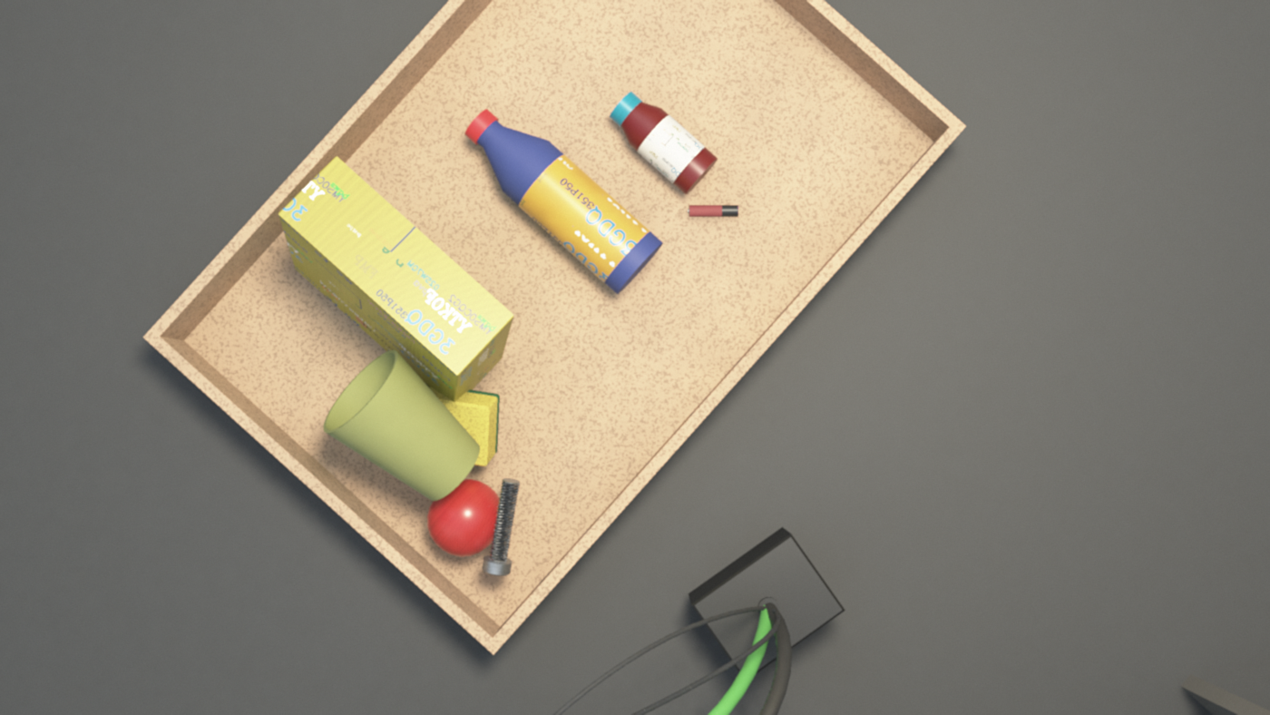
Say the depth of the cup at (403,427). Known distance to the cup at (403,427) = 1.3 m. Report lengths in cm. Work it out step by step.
Depth ~ 130.0 cm, as given
No estimate is needed, so the answer is 130.0 cm.
